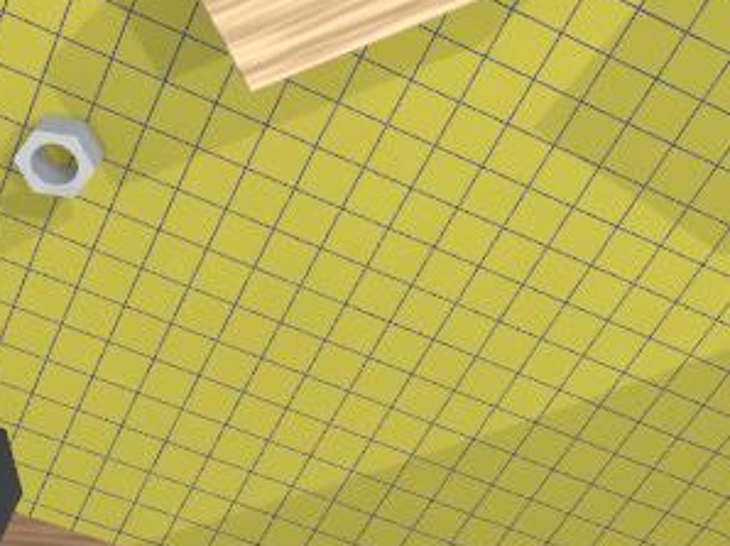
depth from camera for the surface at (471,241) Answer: 0.325 m.
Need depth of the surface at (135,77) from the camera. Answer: 0.3 m.
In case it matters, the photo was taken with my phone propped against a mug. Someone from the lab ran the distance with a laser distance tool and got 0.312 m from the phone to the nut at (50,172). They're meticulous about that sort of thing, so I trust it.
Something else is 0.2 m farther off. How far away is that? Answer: 0.512 m.
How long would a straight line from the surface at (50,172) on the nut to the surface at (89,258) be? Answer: 0.032 m.
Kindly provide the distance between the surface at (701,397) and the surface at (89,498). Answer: 0.207 m.
